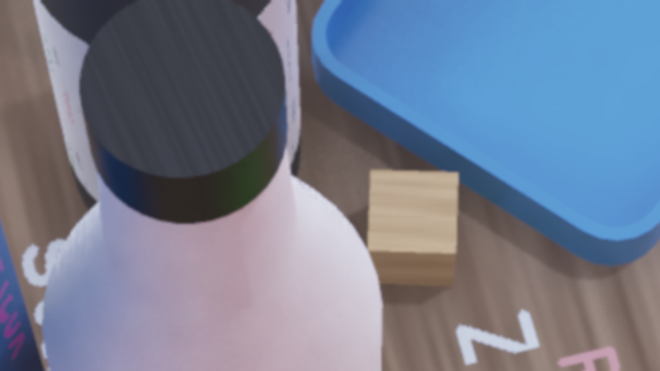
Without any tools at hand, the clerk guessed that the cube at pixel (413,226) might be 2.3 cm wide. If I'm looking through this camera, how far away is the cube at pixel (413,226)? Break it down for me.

Actual size ≈ 1.9 cm
Opposite edges: (368, 226), (455, 229)
Apparent size = √((455 - 368)² + (229 - 226)²) = 87 px
Focal length ≈ 2810 px
Distance from the camera = focal length · actual size / apparent size = 2810 · 1.9 / 87 = 61.4 cm
